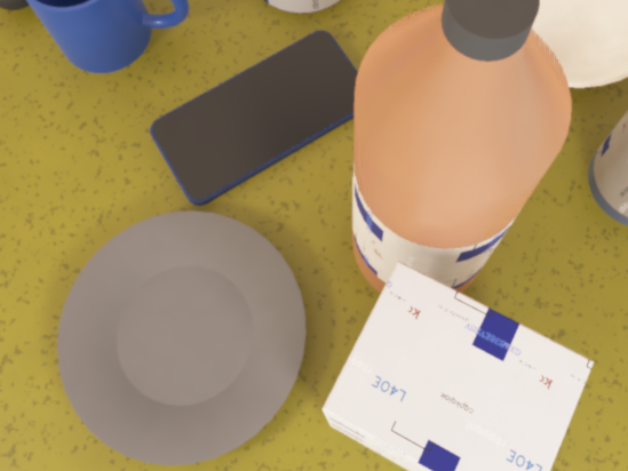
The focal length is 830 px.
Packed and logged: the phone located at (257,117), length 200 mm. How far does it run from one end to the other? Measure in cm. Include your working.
True span = 20.0 cm, as given
There's nothing to calculate: the length is 20.0 cm.
